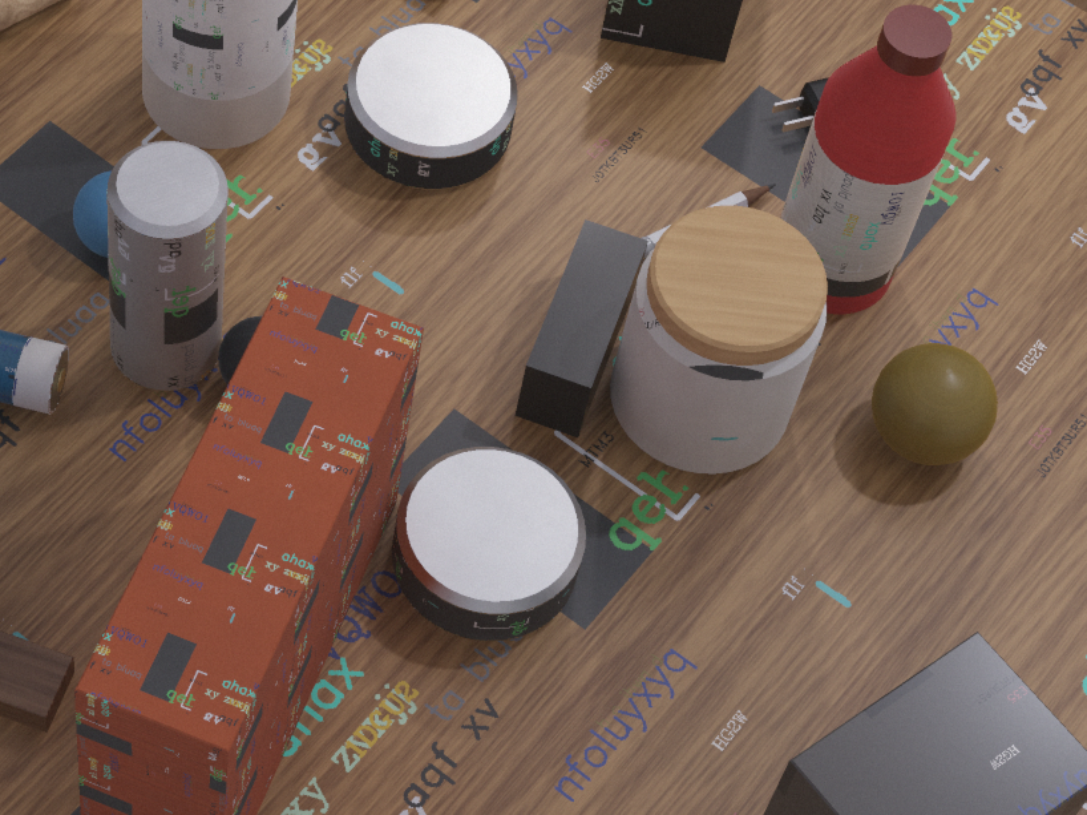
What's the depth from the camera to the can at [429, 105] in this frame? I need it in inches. 52.5 inches
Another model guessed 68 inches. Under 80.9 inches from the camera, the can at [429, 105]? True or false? True
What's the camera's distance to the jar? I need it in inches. 46.2 inches
